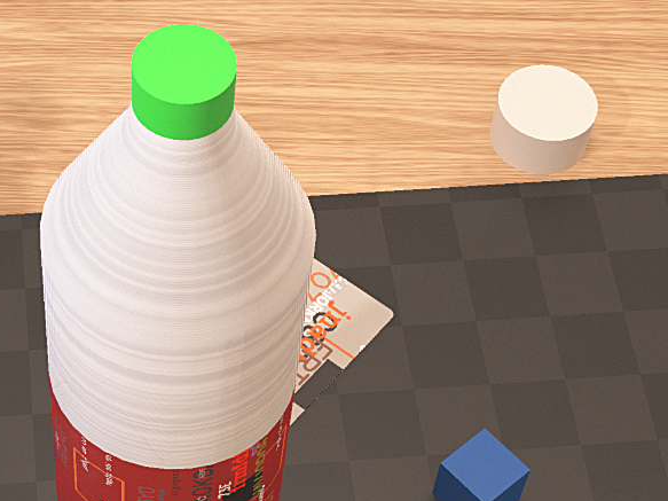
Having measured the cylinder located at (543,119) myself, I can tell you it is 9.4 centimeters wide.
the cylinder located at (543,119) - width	9.4 centimeters
